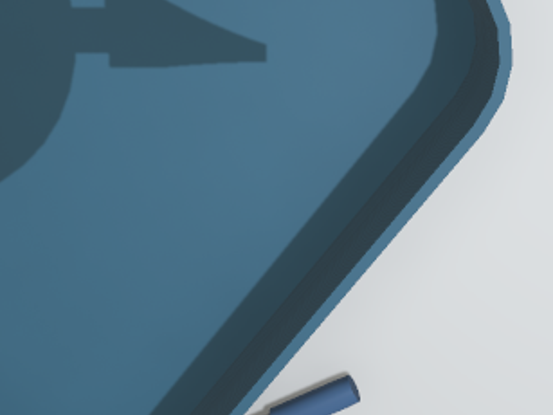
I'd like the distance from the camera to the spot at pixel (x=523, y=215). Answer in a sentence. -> Its depth is about 31.7 cm.
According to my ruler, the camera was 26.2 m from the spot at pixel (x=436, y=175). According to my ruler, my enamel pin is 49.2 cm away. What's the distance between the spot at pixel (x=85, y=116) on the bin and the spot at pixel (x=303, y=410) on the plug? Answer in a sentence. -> It comes to 13.7 cm.
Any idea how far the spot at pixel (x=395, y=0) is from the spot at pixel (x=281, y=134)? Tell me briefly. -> About 6.2 cm.
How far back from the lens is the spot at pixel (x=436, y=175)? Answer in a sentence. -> About 26.2 cm, going by the photo. Is 26.2 m a typo?
